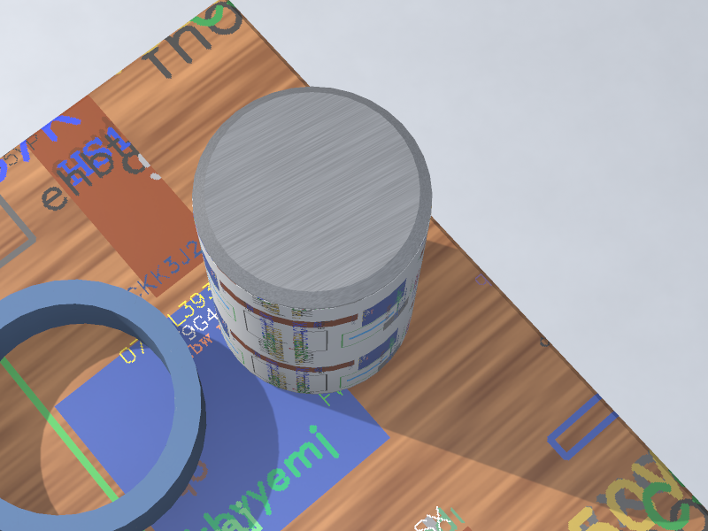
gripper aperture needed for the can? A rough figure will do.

Somewhere near 3 in.

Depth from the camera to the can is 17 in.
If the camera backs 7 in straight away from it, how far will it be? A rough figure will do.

Going by the figure you gave, it's 24 in.

